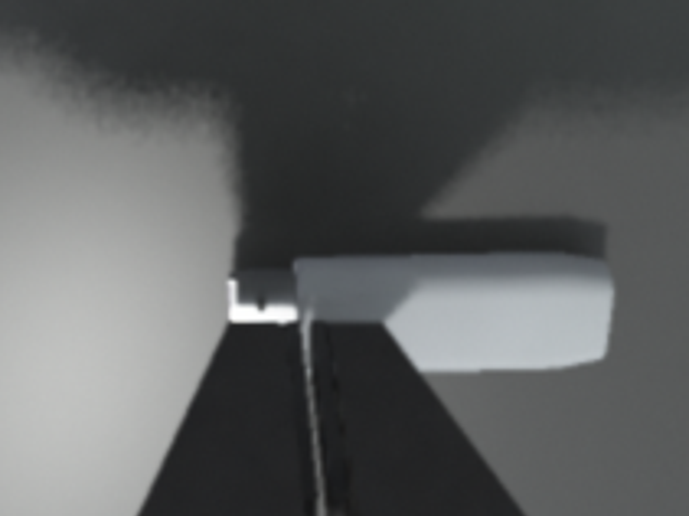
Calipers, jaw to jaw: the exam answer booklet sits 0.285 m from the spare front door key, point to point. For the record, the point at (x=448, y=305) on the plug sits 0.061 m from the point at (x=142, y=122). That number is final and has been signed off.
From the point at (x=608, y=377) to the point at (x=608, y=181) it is 0.041 m.
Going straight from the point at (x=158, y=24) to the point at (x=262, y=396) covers 0.061 m.
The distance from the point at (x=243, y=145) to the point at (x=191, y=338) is 0.039 m.
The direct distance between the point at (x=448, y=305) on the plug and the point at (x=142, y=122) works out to 0.061 m.
